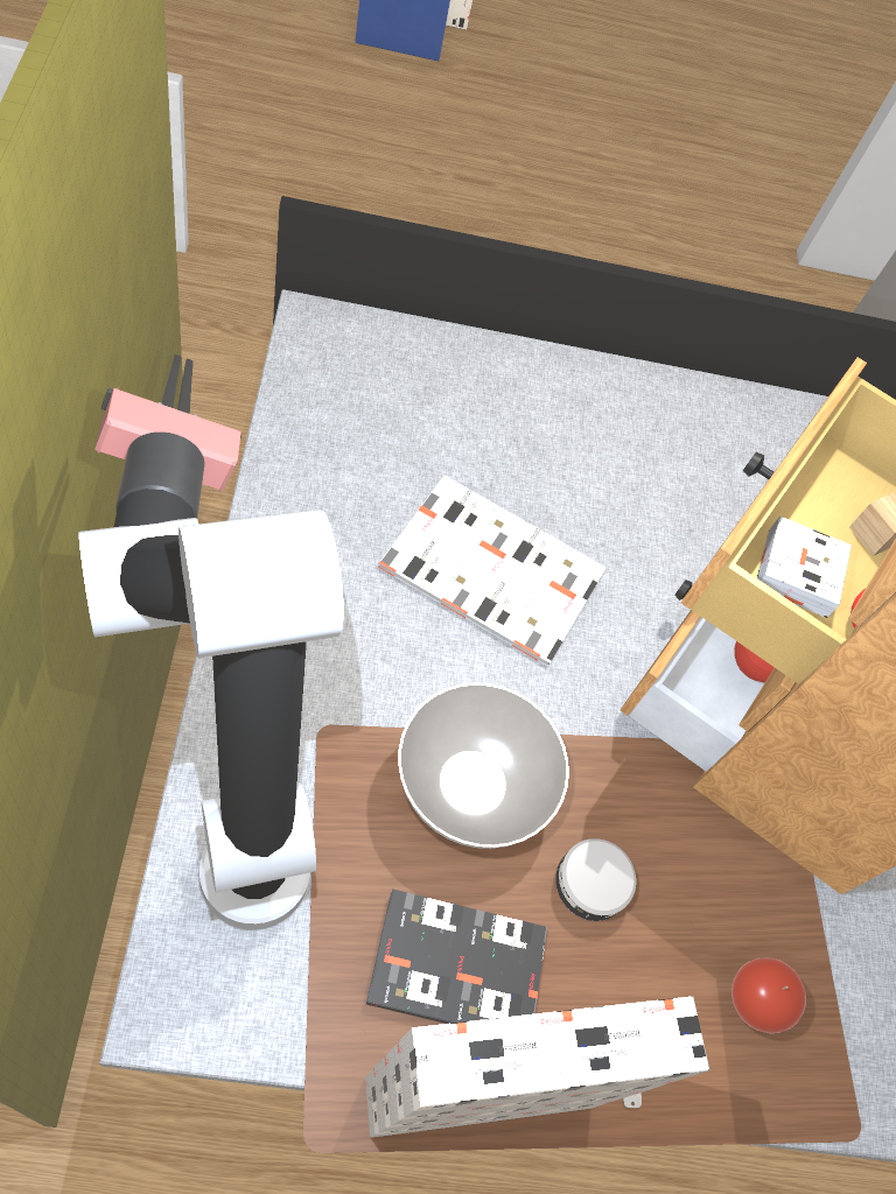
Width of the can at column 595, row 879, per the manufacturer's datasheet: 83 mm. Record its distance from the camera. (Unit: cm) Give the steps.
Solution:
Physical size = 8.3 cm (as stated)
Endpoints: (568, 852), (623, 907)
Size in pixels = sqrt((623 - 568)^2 + (907 - 852)^2) = 78 px
Focal length ≈ 1100 px
Depth = focal length * physical size / size in pixels = 1100 * 8.3 / 78 = 117.1 cm
